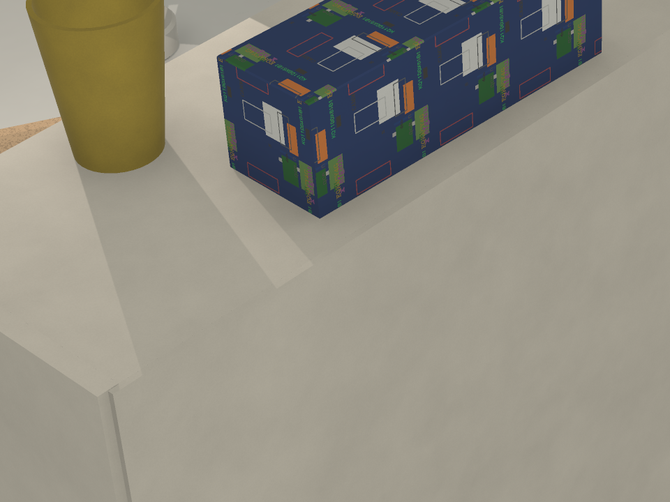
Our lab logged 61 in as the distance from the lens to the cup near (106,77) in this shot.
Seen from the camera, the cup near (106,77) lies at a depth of 61 in.
